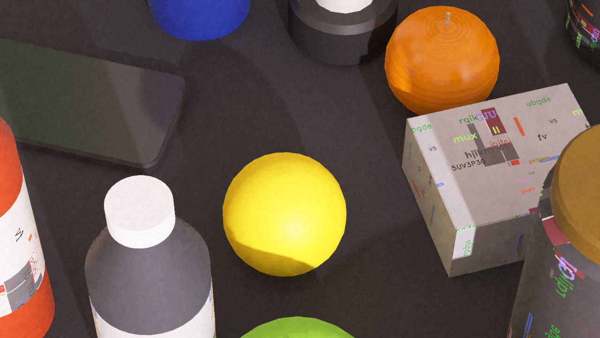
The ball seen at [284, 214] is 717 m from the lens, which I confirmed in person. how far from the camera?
About 717mm, going by the photo. Is 717 m a typo?

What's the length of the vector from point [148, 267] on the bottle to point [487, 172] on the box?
around 223mm

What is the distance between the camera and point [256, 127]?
around 830mm

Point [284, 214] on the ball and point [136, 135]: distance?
around 138mm

